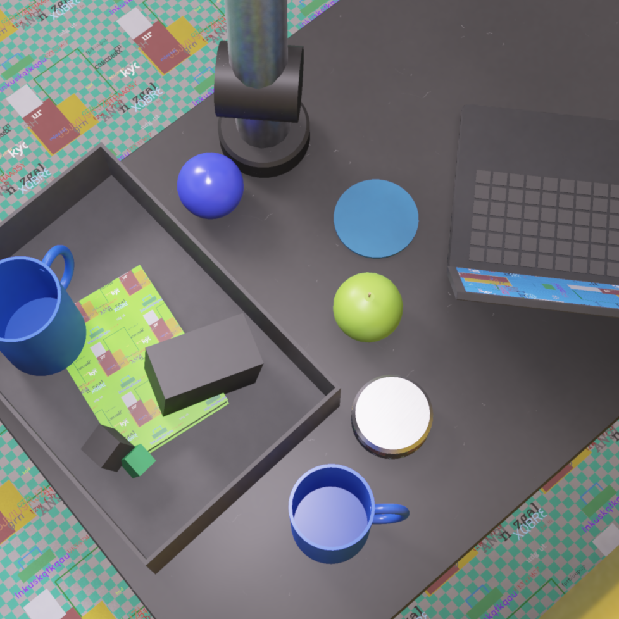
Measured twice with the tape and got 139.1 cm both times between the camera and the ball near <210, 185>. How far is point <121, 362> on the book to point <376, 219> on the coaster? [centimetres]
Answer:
around 35.2 cm
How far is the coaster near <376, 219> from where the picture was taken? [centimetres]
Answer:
around 145.3 cm
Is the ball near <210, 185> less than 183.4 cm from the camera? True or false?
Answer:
true
